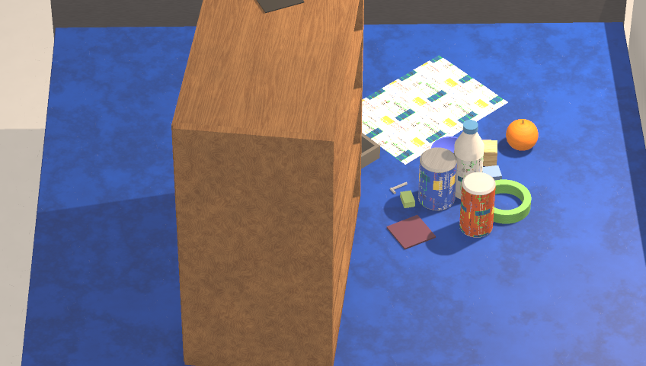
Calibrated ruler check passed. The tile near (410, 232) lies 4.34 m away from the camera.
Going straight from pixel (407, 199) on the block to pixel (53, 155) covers 0.68 m.
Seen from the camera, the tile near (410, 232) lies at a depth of 4.34 m.
